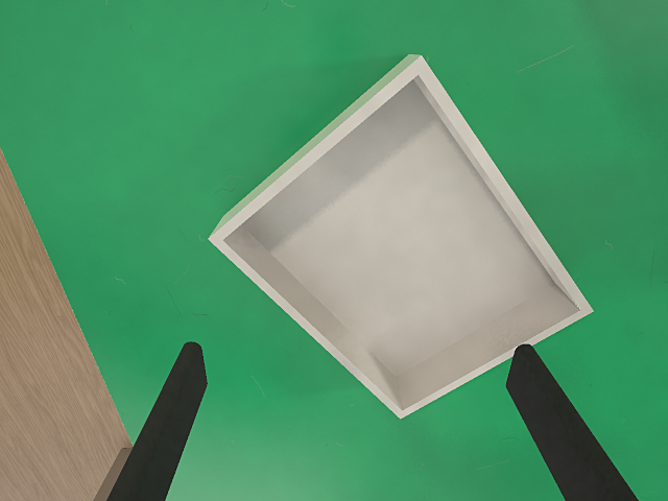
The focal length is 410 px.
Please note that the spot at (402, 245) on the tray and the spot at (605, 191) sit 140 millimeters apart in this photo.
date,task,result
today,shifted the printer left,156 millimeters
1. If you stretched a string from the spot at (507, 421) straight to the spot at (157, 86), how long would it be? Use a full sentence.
Going straight from the spot at (507, 421) to the spot at (157, 86) covers 388 millimeters.
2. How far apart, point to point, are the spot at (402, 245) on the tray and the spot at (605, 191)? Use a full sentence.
Measured point to point, the spot at (402, 245) on the tray and the spot at (605, 191) are 140 millimeters apart.
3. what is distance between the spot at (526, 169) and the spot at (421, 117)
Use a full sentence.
Taking depth into account, the spot at (526, 169) and the spot at (421, 117) are 80 millimeters apart.
